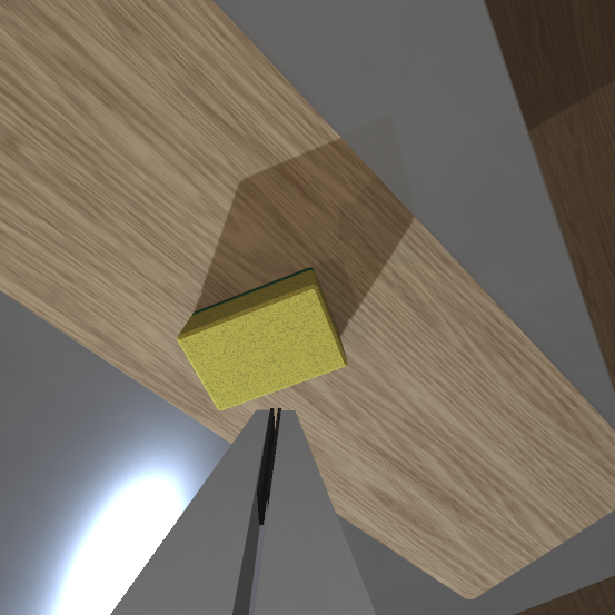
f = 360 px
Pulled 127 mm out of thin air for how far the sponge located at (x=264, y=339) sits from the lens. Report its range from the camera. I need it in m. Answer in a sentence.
The depth is 0.211 m.
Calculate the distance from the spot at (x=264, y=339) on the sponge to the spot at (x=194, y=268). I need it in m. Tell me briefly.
Close to 0.069 m.
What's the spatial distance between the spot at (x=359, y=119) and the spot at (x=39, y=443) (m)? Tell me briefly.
Estimated: 0.324 m.
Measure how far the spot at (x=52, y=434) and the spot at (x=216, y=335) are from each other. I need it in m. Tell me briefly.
approx 0.176 m
